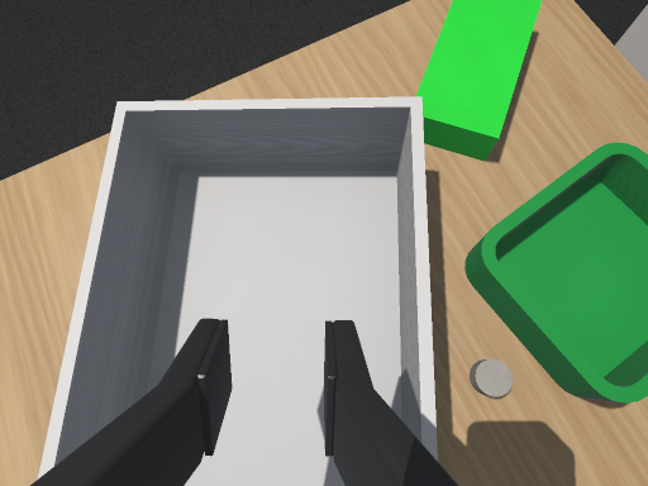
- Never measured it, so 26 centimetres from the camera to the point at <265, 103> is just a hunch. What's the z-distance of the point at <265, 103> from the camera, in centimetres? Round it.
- Roughly 19 centimetres from the viewpoint.
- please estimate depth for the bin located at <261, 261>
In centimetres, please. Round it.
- About 23 centimetres.
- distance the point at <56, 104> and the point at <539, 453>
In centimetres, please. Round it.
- Estimated: 144 centimetres.
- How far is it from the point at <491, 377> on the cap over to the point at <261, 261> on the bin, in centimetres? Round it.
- I'd say 13 centimetres.
